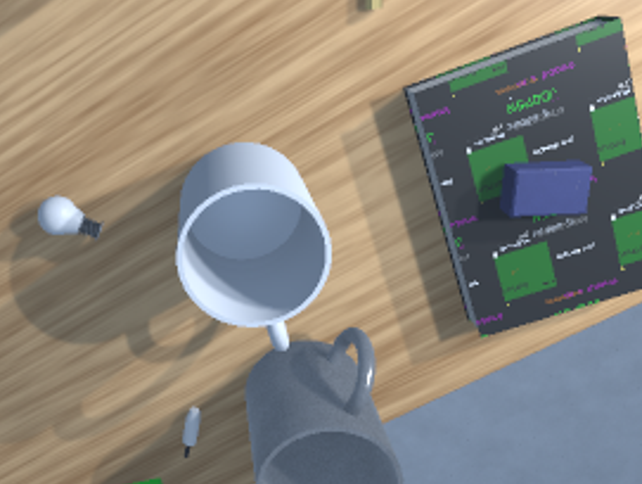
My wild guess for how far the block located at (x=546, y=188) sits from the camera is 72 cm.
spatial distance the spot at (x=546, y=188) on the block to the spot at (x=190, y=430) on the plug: 28.5 cm
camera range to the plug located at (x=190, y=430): 51.3 cm
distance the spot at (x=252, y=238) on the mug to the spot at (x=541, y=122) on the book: 18.5 cm
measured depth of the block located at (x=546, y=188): 45.3 cm
